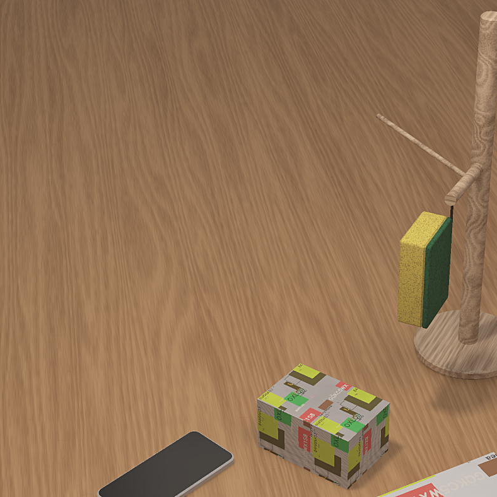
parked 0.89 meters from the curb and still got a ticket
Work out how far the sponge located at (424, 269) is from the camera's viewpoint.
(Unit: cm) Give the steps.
Actual size ≈ 12.6 cm
Edges: (420, 326), (427, 212)
Size in the image = √((427 - 420)² + (326 - 212)²) = 114 px
Focal length ≈ 1340 px
Depth = focal length · actual size / size in the image = 1340 · 12.6 / 114 = 148.1 cm
